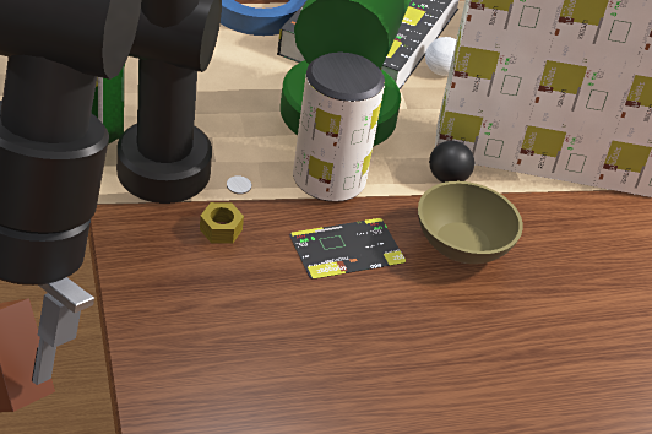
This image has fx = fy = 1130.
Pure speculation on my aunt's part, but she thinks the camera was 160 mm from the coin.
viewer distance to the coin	1013 mm
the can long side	133 mm
